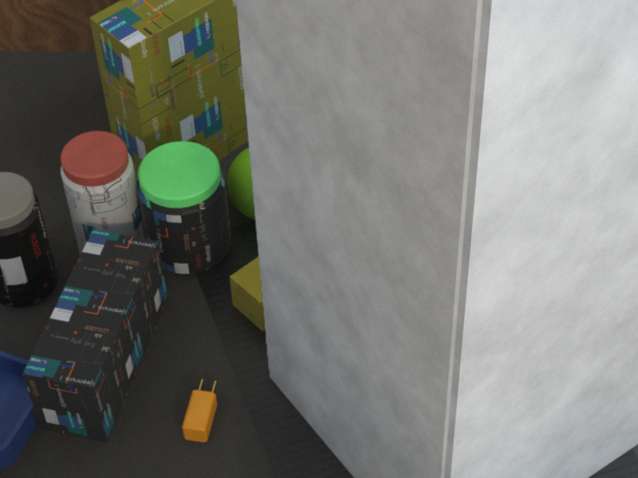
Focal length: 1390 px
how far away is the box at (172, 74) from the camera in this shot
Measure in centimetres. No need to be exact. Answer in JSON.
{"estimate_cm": 138}
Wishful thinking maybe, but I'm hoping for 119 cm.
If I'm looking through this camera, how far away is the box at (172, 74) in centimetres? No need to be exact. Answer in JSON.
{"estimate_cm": 138}
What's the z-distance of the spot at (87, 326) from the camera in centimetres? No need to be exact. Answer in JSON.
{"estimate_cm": 126}
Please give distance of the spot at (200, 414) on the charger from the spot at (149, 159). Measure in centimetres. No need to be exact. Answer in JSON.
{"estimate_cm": 26}
